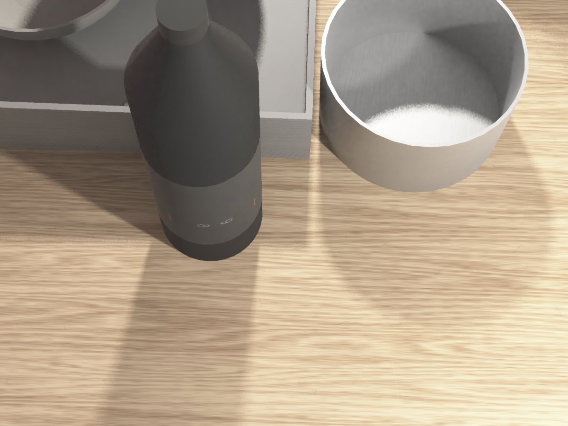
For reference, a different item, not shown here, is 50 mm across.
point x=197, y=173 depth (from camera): 694 mm
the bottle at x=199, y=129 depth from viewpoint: 639 mm
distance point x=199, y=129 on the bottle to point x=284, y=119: 196 mm
